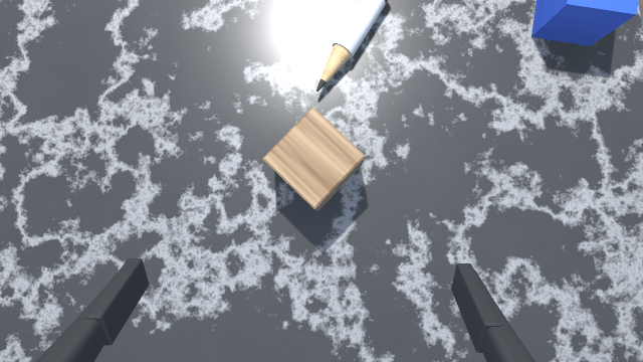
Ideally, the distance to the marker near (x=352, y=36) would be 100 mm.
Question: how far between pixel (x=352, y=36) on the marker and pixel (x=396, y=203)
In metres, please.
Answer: 0.121 m

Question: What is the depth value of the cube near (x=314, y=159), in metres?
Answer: 0.221 m

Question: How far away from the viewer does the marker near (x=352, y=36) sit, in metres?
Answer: 0.257 m

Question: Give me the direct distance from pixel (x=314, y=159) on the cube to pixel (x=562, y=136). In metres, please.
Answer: 0.179 m

